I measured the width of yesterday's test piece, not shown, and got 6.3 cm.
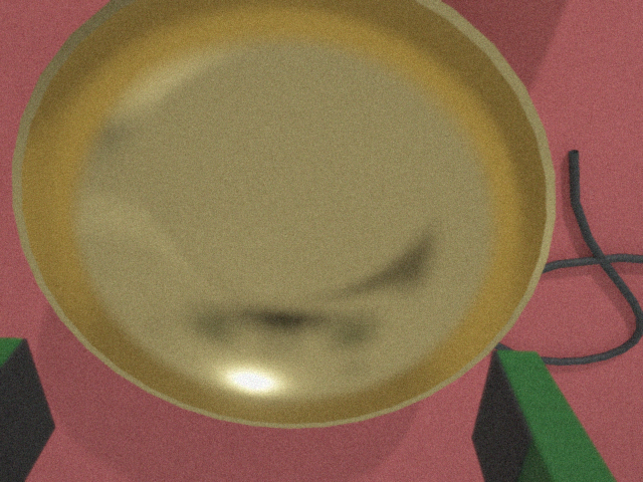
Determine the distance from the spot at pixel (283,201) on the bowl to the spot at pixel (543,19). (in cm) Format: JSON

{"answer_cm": 12}

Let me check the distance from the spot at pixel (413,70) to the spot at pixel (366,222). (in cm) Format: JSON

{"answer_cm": 7}

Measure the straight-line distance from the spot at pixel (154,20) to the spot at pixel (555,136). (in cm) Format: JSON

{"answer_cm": 15.7}

